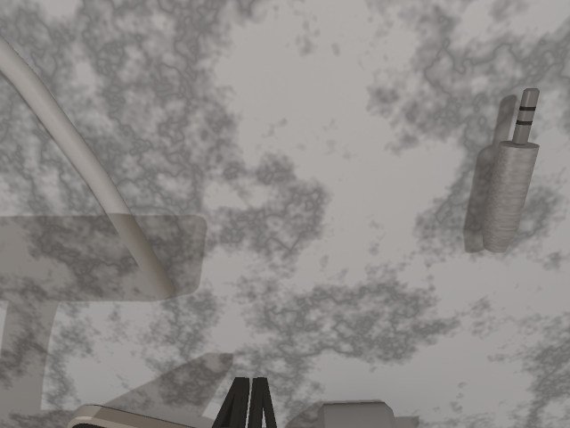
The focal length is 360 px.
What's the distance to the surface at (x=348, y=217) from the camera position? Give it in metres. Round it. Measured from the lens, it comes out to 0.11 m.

0.11 m

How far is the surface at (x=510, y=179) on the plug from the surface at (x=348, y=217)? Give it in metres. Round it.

Roughly 0.04 m

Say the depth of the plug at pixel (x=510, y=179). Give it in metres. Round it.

Roughly 0.09 m

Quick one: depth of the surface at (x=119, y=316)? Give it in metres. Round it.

Roughly 0.13 m

